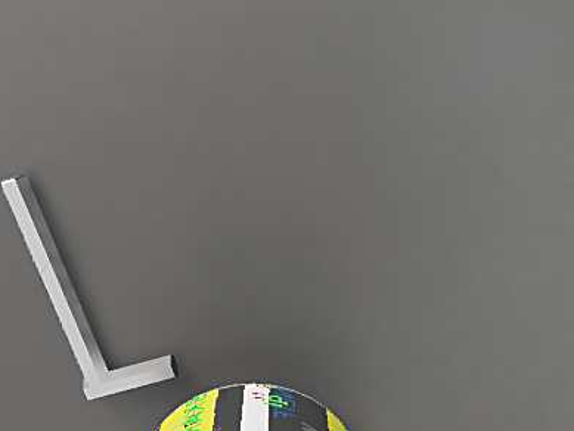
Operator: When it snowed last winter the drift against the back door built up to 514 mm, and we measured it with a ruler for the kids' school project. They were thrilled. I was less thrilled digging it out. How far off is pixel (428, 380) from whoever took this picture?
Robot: Approx. 234 mm.
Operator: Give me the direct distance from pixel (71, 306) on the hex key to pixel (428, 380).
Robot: Approx. 117 mm.
